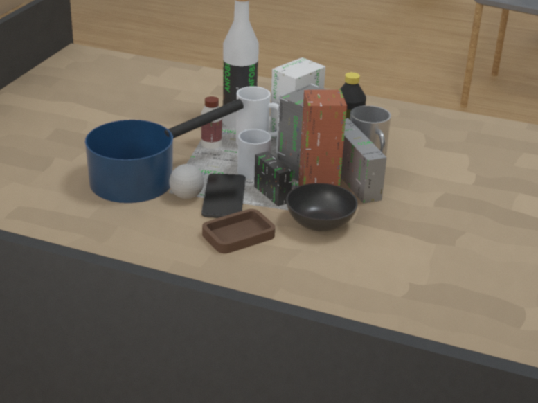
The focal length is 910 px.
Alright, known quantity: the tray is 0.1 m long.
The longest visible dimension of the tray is 0.1 m.
